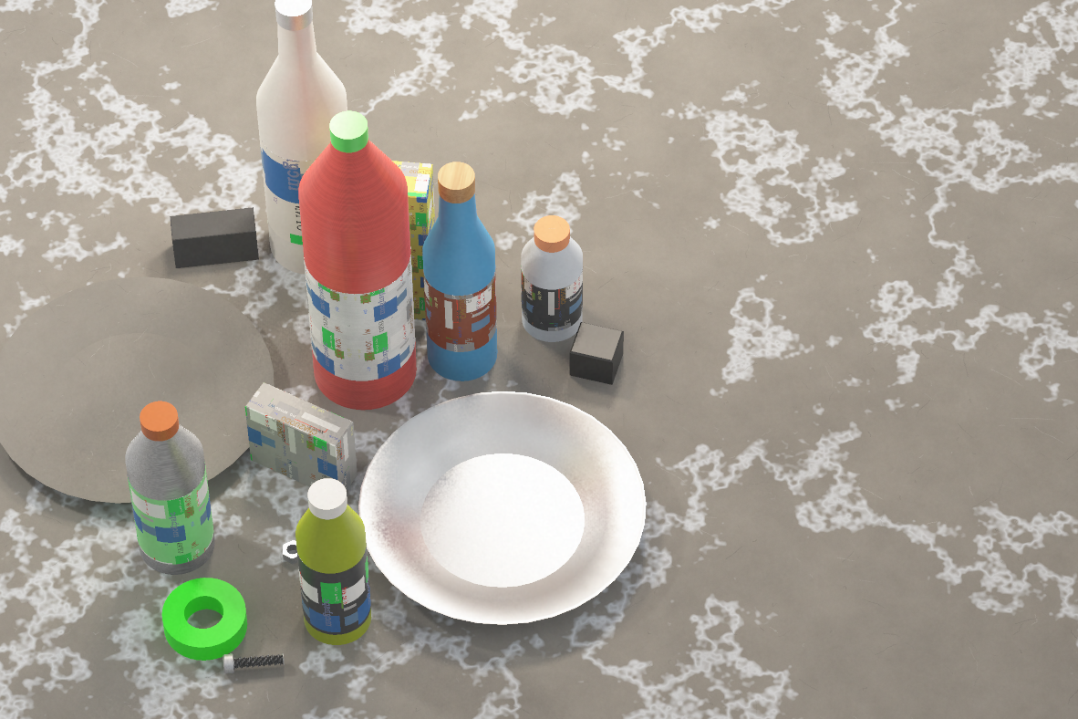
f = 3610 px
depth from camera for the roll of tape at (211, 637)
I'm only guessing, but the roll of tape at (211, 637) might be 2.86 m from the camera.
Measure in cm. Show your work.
True span ≈ 6.6 cm
Opposite edges: (164, 624), (245, 613)
Span in pixels = sqrt((245 - 164)^2 + (624 - 613)^2) = 82 px
Depth = focal length * true span / span in pixels = 3610 * 6.6 / 82 = 290.6 cm
